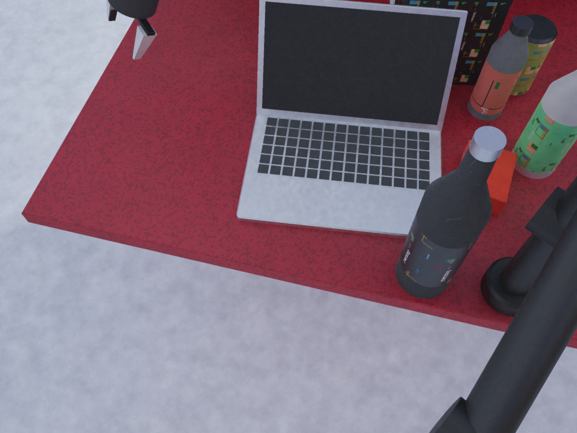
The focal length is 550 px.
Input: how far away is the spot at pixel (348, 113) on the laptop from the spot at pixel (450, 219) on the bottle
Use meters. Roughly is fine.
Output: 0.35 m
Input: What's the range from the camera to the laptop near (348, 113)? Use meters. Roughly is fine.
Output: 0.89 m
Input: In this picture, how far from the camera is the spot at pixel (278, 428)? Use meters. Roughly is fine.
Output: 1.48 m
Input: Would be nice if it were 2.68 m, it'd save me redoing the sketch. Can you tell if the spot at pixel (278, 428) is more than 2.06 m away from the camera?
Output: no
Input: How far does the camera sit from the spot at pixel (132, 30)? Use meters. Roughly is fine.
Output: 1.02 m
